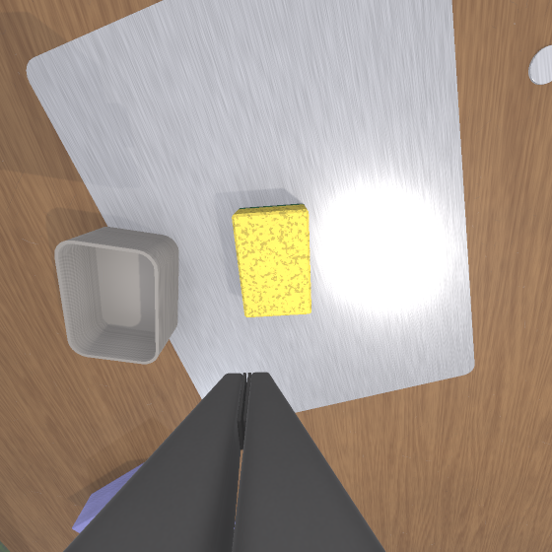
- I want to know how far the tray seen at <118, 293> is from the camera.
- approx. 261mm
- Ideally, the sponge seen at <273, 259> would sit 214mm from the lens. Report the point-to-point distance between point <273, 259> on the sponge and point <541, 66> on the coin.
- approx. 231mm
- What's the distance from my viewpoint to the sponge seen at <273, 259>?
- approx. 213mm
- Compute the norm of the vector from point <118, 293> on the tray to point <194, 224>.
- approx. 102mm
